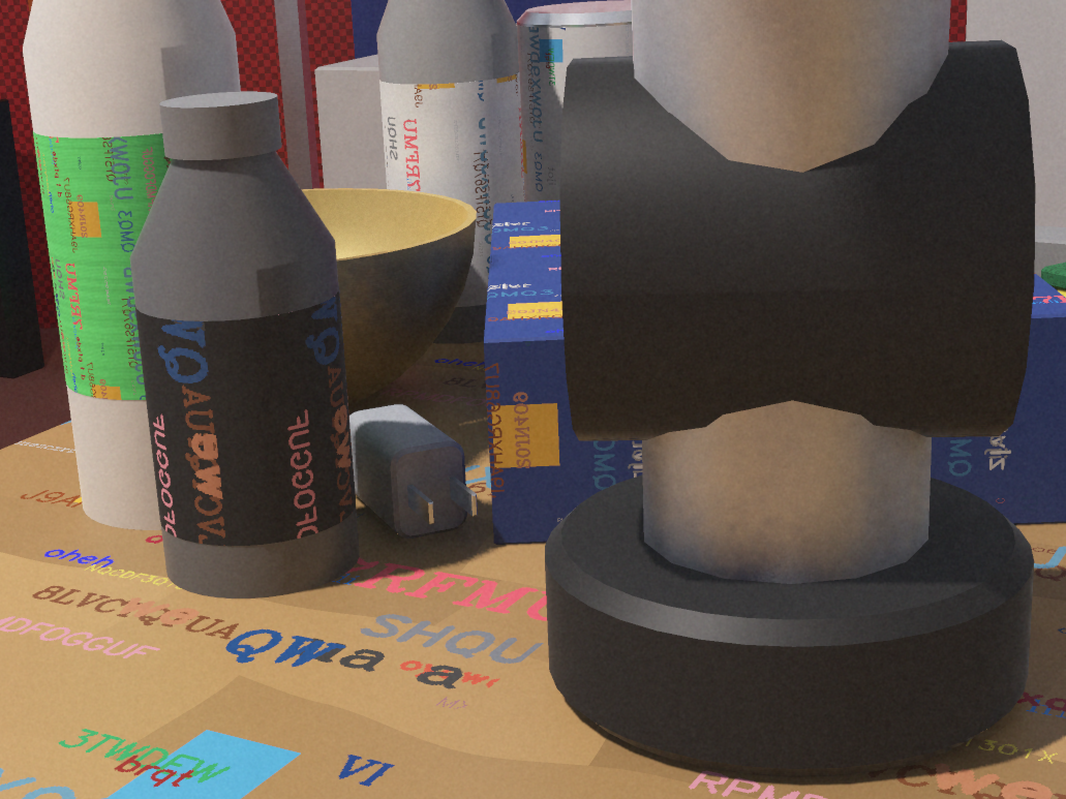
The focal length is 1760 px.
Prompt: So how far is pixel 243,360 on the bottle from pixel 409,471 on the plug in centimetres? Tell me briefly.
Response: Approximately 6.9 centimeters.

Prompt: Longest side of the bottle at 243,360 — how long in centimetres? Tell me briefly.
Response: About 13 centimeters.

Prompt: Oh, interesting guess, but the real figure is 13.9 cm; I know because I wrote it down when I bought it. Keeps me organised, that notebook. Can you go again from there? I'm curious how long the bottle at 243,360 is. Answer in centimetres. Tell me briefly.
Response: 13.9 centimeters end to end.

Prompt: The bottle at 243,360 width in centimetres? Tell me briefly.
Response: 5.6 centimeters wide.

